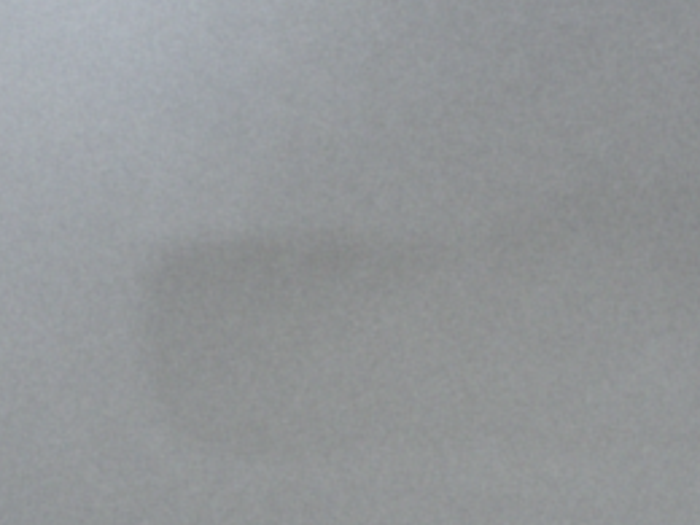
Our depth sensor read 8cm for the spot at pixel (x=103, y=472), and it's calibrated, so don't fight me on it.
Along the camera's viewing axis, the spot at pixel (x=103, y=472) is 8cm out.
